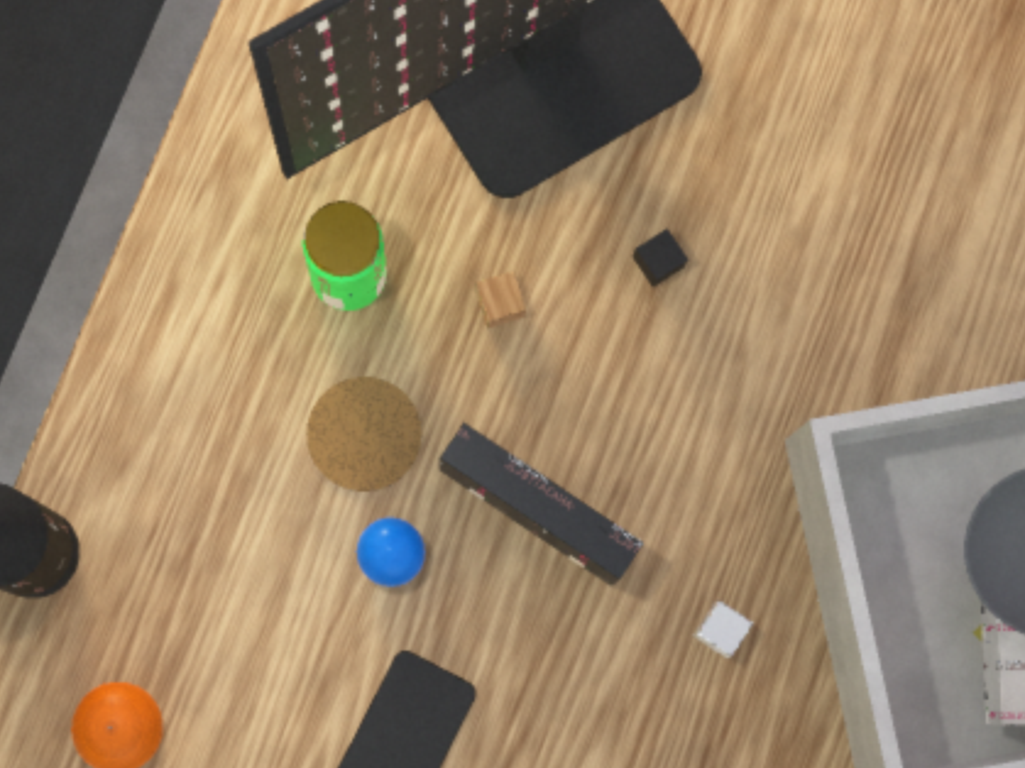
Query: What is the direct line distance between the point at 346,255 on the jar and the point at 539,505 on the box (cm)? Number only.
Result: 25
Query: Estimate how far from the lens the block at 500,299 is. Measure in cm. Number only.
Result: 176
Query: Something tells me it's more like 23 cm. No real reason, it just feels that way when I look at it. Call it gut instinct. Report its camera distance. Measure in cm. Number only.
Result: 176
